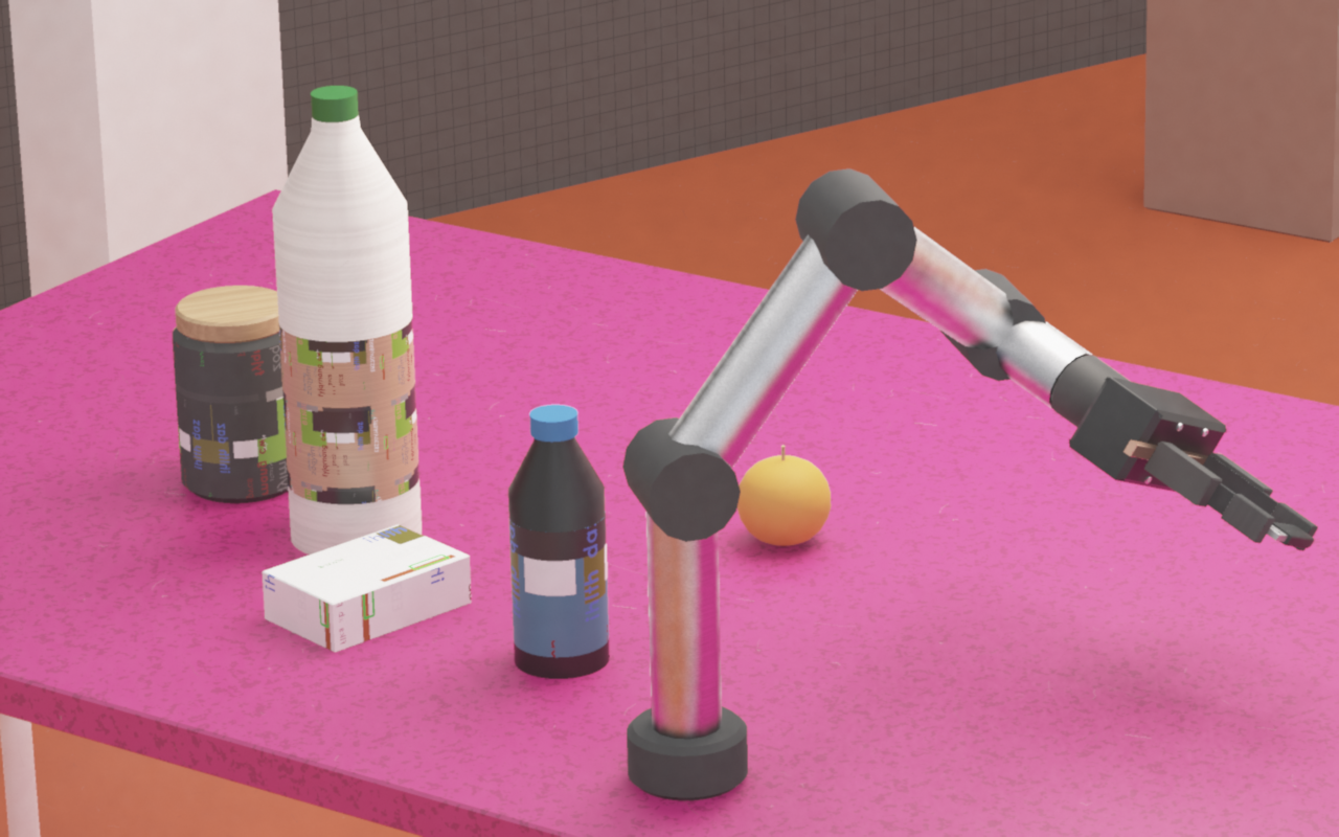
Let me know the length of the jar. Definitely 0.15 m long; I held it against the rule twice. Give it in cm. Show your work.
Actual size ≈ 15.0 cm (given)
So the length is 15.0 cm.
